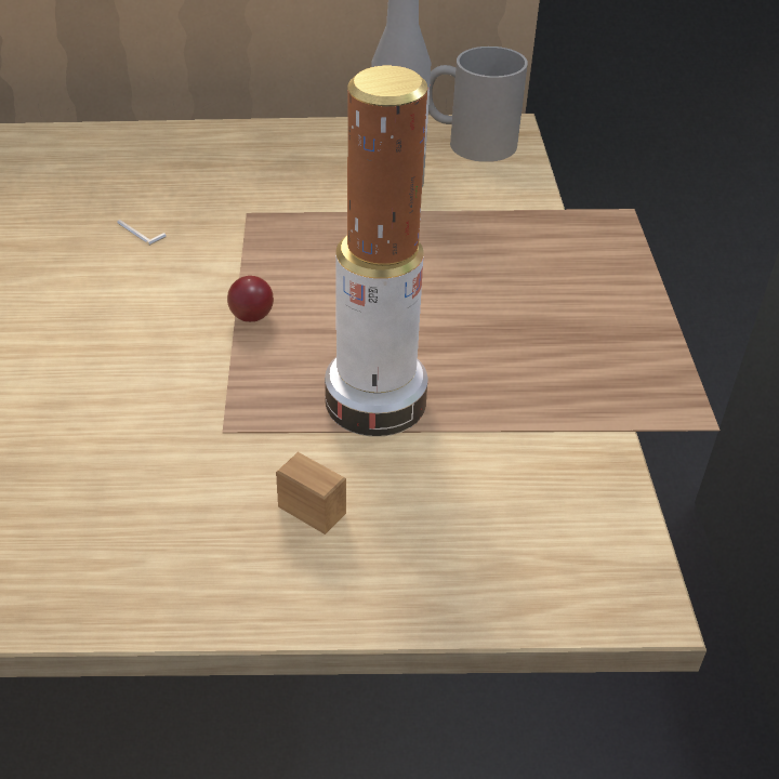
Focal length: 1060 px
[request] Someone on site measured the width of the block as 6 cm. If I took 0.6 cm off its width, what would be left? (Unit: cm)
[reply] 5.4
